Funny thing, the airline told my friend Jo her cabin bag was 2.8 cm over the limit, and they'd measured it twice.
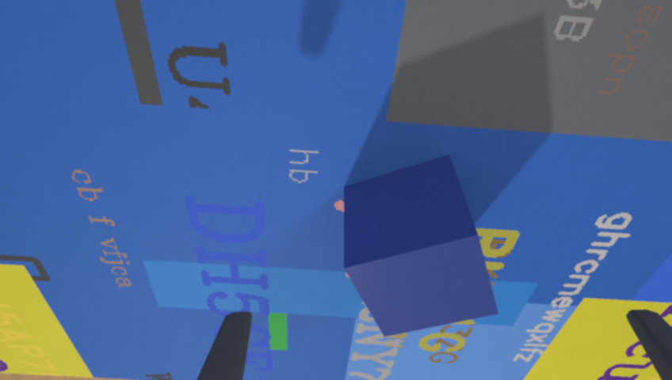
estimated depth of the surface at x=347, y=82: 12.1 cm.
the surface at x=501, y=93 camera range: 12.2 cm.
